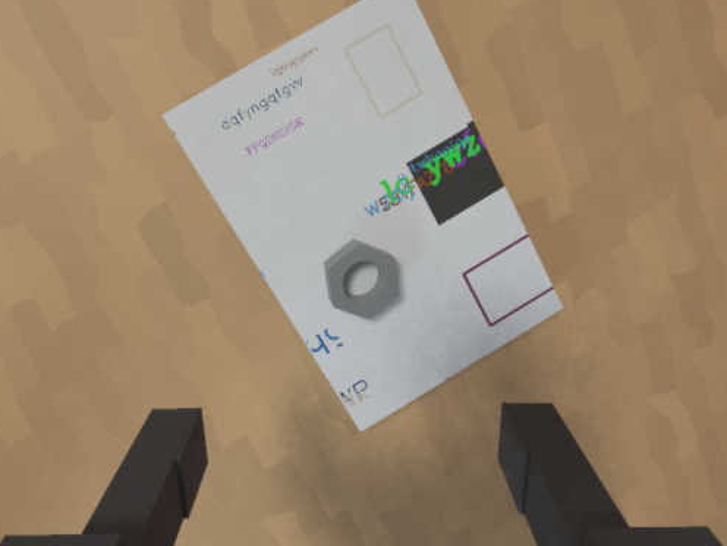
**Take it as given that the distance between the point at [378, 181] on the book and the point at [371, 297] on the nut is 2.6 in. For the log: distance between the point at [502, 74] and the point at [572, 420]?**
The Euclidean distance from the point at [502, 74] to the point at [572, 420] measures 9.7 in.

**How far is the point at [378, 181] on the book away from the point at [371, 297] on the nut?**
Going straight from the point at [378, 181] on the book to the point at [371, 297] on the nut covers 2.6 in.

